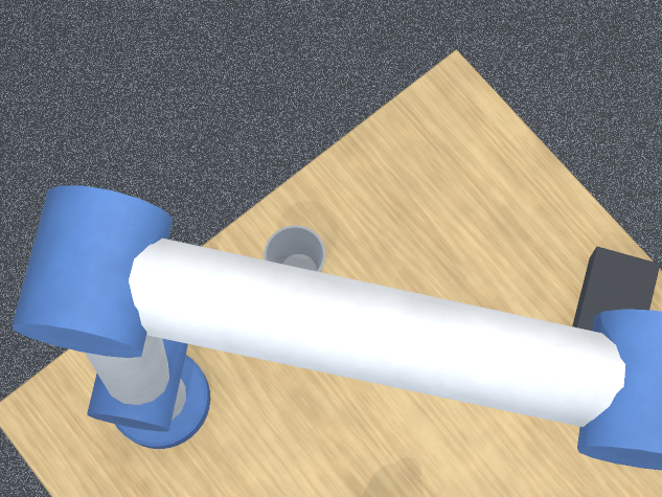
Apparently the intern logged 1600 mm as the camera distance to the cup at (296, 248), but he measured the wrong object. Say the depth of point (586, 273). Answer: About 1533 mm
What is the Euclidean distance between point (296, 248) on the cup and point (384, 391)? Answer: About 215 mm
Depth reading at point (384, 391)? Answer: About 1510 mm
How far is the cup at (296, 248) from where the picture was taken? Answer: About 1544 mm
